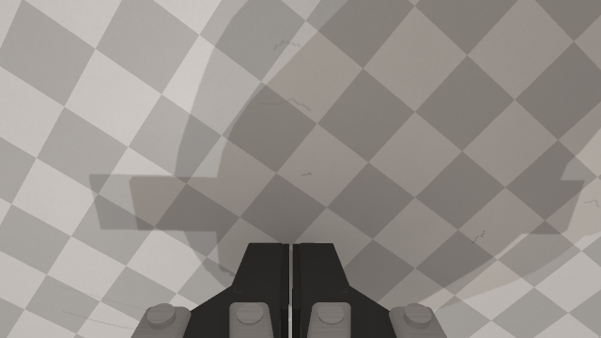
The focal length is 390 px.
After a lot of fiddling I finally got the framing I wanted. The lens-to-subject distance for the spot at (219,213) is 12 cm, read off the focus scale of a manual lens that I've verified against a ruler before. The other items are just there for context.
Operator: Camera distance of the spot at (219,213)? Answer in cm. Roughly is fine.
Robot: 12 cm
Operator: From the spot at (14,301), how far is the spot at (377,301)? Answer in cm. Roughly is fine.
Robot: ~13 cm
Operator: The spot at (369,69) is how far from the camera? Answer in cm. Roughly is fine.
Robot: ~10 cm
